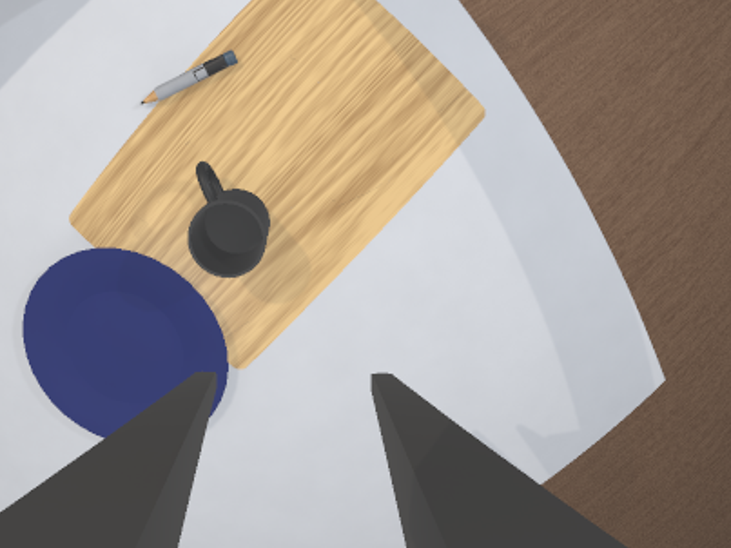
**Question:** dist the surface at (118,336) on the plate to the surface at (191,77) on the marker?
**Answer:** 0.295 m

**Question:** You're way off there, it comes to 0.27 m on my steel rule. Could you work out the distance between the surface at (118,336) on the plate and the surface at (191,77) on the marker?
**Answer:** 0.27 m

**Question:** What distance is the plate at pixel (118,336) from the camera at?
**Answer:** 0.457 m

